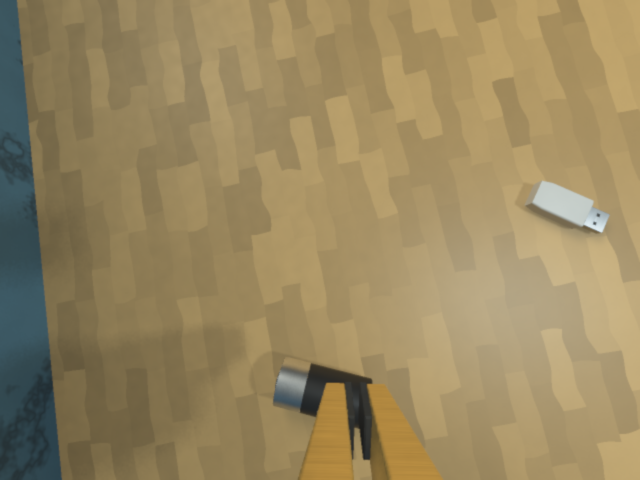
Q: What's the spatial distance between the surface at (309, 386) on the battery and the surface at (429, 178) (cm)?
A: 14
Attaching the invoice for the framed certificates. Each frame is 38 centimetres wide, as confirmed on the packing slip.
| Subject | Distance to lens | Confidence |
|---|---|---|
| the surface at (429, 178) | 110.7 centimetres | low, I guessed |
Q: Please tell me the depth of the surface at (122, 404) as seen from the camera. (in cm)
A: 20.2
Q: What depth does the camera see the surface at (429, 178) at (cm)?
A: 20.5
